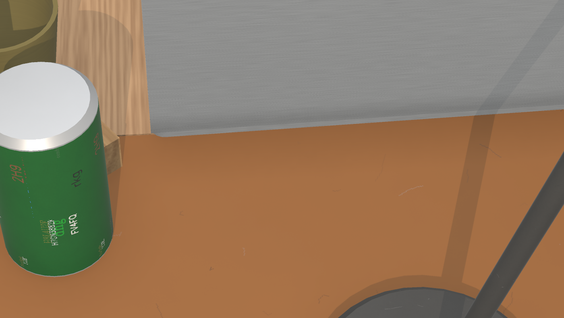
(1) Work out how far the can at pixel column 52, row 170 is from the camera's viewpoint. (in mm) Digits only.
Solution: 634
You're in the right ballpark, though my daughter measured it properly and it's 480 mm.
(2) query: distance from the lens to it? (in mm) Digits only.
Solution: 480
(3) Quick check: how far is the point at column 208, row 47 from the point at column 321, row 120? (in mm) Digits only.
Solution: 119
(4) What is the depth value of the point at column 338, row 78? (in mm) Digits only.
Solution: 542
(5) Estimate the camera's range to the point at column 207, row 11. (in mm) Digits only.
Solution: 460
